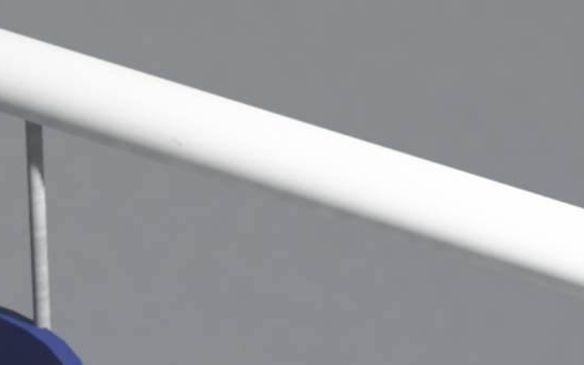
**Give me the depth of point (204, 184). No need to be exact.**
302 cm

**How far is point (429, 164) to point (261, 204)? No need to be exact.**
245 cm

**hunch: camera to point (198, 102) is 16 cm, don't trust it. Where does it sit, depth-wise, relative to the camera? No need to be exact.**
54 cm

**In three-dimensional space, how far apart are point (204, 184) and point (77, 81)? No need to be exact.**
248 cm

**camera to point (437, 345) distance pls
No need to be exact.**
274 cm

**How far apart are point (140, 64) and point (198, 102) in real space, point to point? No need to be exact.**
273 cm

